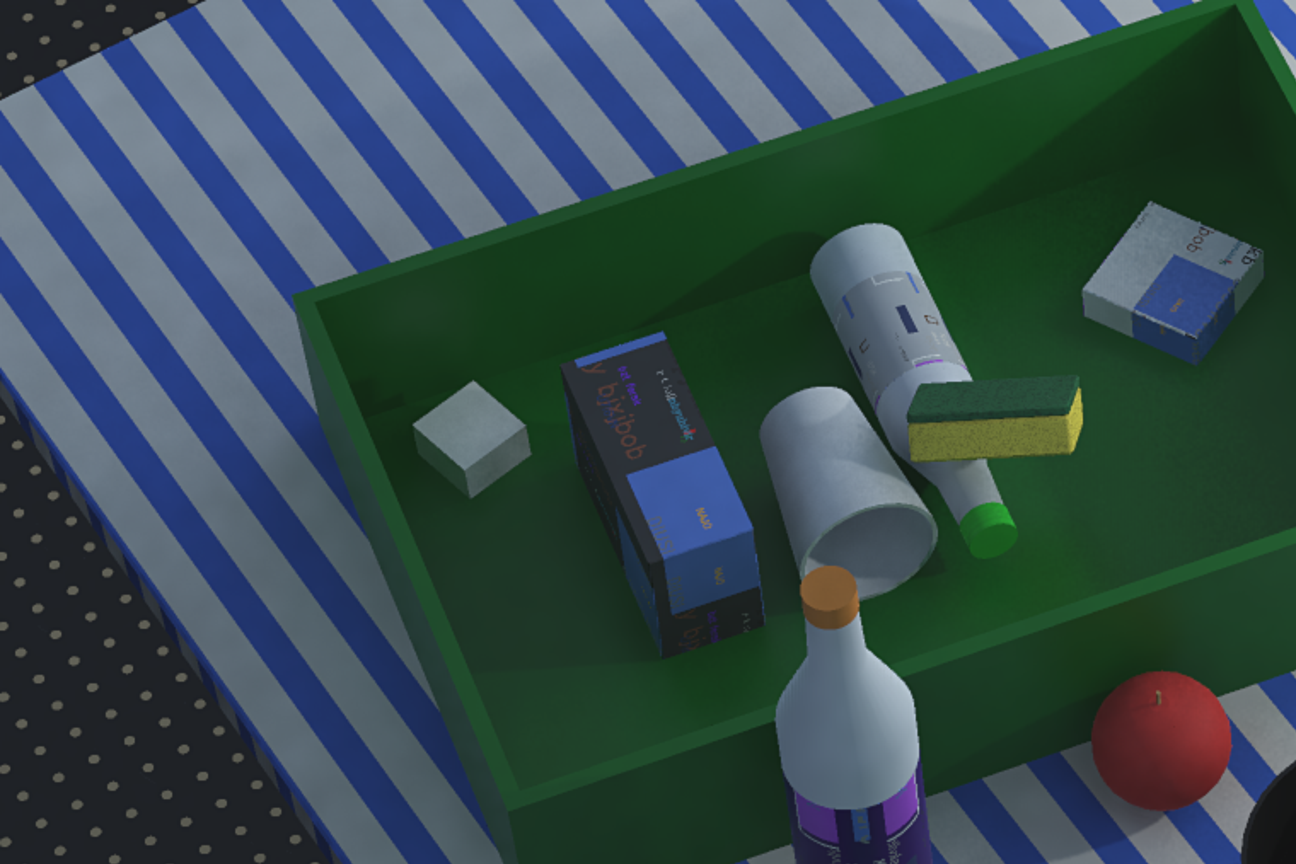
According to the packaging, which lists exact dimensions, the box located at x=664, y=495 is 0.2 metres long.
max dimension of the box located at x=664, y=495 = 0.2 metres
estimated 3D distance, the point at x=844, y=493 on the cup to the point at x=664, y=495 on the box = 0.1 metres
